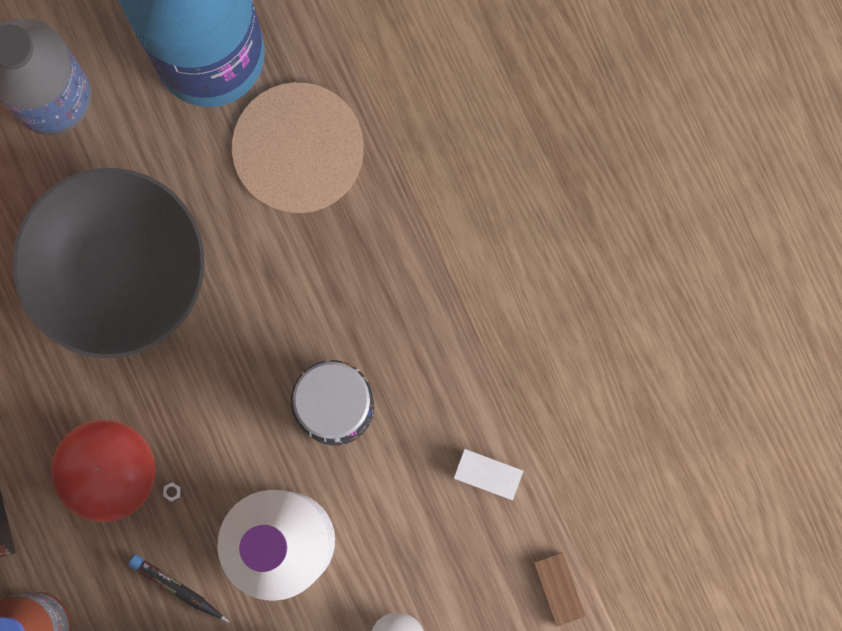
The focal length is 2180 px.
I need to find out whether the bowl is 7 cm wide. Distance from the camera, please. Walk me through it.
Physical size ≈ 14.5 cm
Opposite edges: (18, 233), (199, 293)
Apparent size = √((199 − 18)² + (293 − 233)²) = 191 px
Depth = focal length × physical size ÷ apparent size = 2180 × 14.5 ÷ 191 = 165.5 cm
